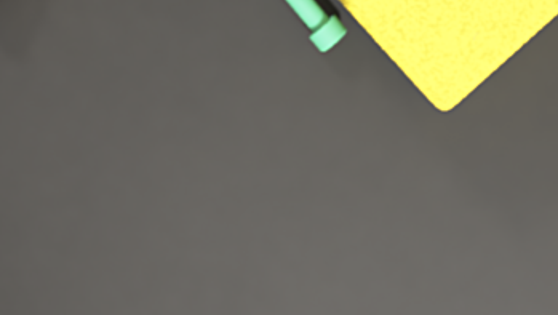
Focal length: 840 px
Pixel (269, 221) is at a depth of 26 centimeters.
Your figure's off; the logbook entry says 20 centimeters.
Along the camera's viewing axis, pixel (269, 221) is 20 centimeters out.
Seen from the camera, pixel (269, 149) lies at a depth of 20 centimeters.
